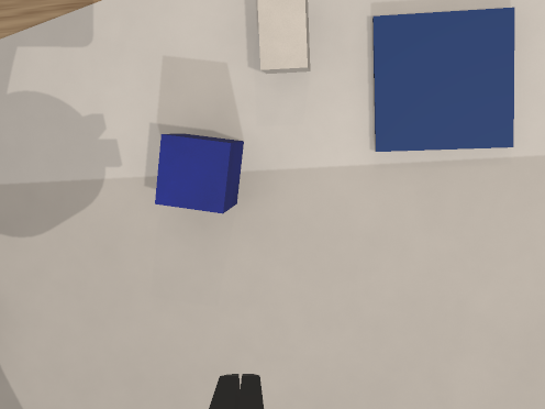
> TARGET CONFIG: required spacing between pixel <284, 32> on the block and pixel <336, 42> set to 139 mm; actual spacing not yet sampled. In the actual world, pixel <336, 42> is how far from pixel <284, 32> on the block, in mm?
43
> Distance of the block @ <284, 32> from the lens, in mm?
352
